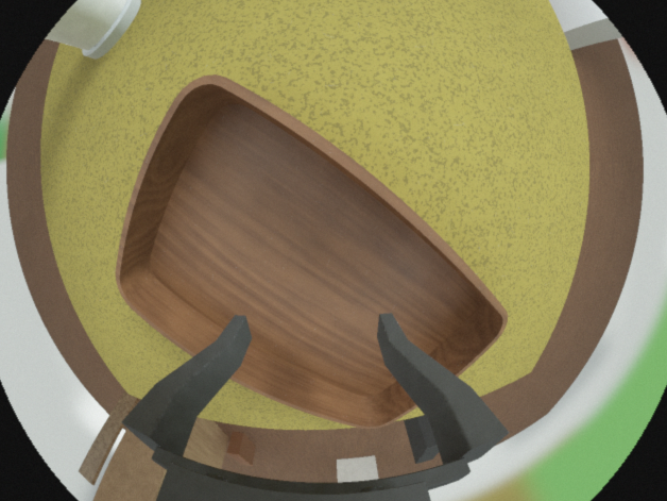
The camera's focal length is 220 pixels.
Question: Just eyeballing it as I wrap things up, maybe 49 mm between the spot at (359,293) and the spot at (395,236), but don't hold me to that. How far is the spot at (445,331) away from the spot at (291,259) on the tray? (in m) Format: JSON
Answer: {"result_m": 0.159}

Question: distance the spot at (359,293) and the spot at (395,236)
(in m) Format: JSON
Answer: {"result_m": 0.051}

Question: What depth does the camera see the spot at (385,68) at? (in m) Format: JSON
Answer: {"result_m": 0.117}

